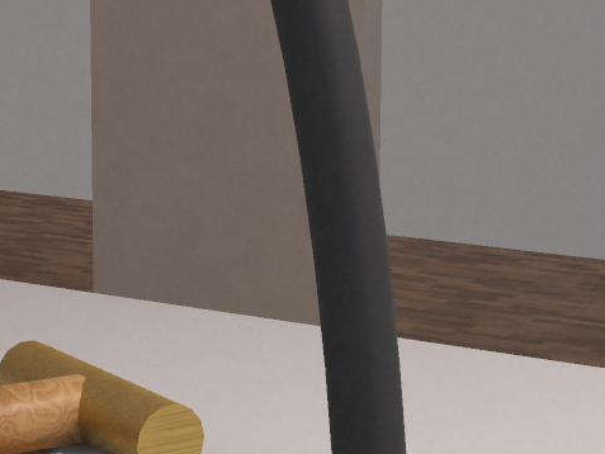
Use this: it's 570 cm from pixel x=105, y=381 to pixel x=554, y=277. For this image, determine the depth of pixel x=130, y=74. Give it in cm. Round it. 430
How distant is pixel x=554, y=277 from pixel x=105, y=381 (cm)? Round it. 570
